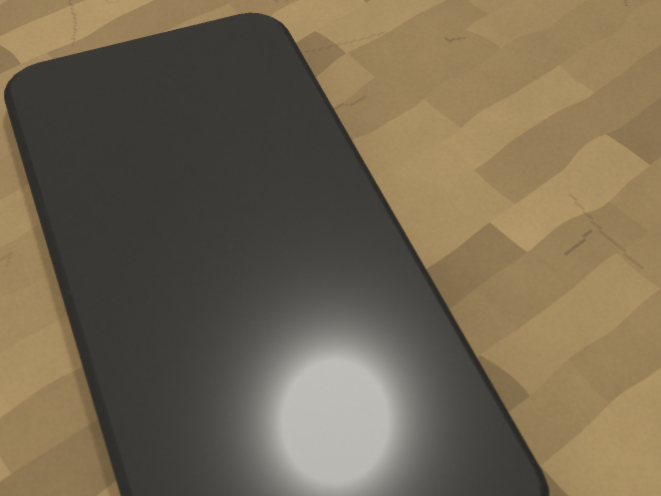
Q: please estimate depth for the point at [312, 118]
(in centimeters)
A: The camera sees the point at [312, 118] at a depth of 23.5 cm.
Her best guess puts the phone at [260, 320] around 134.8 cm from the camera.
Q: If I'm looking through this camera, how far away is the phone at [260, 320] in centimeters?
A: Along the camera's viewing axis, the phone at [260, 320] is 20.1 cm out.
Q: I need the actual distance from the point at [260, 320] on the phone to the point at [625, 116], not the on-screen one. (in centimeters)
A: The segment joining the point at [260, 320] on the phone and the point at [625, 116] has a length of 10.8 cm.
